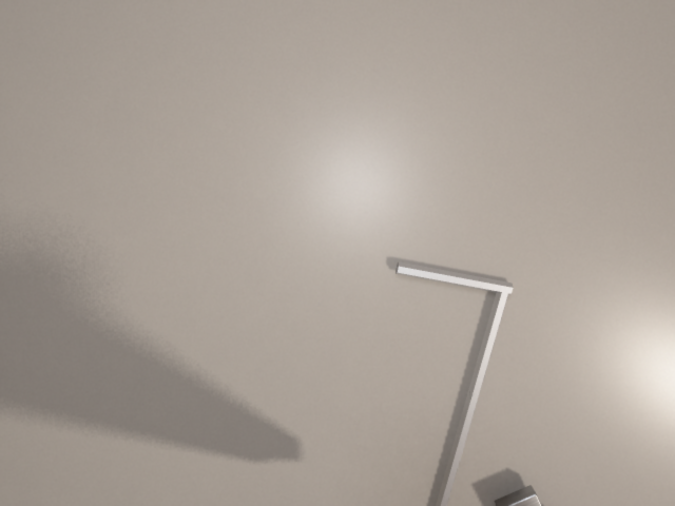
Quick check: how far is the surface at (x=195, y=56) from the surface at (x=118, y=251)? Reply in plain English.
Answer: A straight line from the surface at (x=195, y=56) to the surface at (x=118, y=251) would be 5.4 cm long.
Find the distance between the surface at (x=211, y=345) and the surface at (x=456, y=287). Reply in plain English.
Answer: The Euclidean distance from the surface at (x=211, y=345) to the surface at (x=456, y=287) measures 6.9 cm.
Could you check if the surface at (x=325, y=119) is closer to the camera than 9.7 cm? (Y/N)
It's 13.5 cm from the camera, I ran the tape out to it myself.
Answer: N
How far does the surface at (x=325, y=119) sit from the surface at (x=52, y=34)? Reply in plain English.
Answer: Going straight from the surface at (x=52, y=34) to the surface at (x=325, y=119) covers 6.8 cm.
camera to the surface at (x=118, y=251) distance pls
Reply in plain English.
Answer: Along the camera's viewing axis, the surface at (x=118, y=251) is 14.2 cm out.
